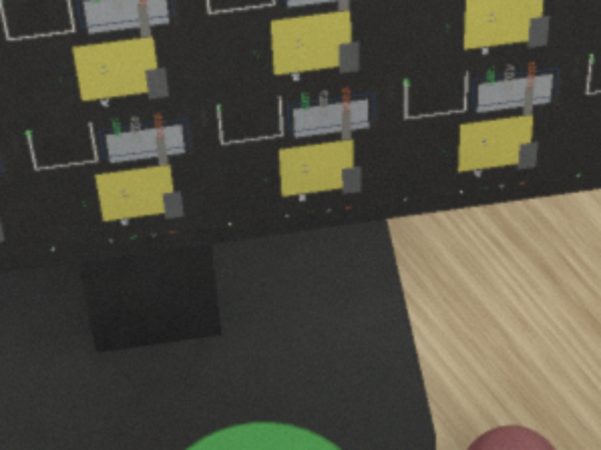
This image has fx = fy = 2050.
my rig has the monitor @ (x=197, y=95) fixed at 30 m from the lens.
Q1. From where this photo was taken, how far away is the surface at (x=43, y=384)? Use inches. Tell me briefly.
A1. Depth: 34.7 in.

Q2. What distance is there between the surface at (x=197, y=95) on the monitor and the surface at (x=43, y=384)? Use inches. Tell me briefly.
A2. Approximately 7.3 in.

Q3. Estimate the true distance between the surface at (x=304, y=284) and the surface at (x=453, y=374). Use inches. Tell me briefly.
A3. Around 3.1 in, point to point.

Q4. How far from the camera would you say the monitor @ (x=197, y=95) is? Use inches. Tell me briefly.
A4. 30 m can't be right. It looks like about 29.8 in.

